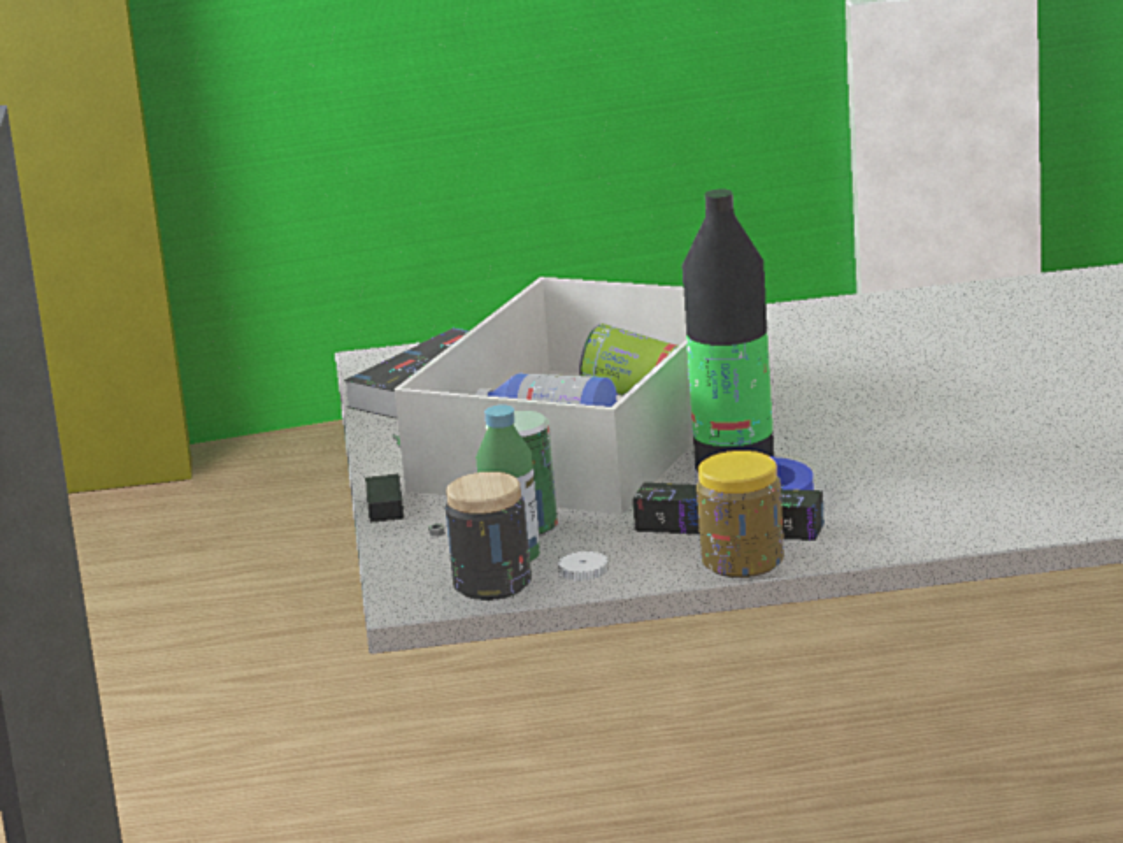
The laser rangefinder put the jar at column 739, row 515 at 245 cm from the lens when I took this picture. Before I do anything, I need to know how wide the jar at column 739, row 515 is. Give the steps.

Depth = 245.0 cm (given)
Edges: (698, 517), (781, 512)
Apparent size = sqrt((781 - 698)^2 + (517 - 512)^2) = 83 px
Focal length: about 2710 px
Actual size = depth * apparent size / focal length = 245.0 * 83 / 2710 = 7.5 cm
